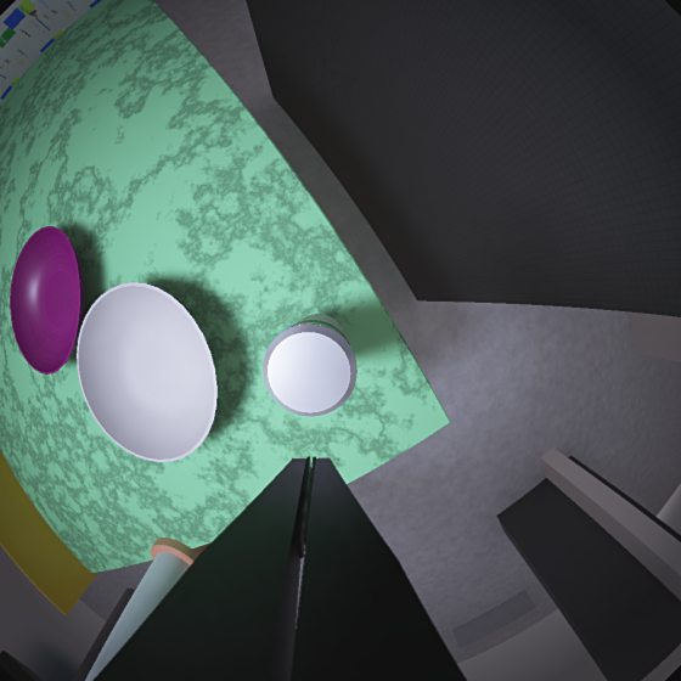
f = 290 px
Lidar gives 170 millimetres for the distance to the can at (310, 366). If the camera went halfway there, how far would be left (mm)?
85 millimetres
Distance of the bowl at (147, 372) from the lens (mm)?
approx. 309 millimetres
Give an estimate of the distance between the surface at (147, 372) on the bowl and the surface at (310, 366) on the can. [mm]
approx. 264 millimetres
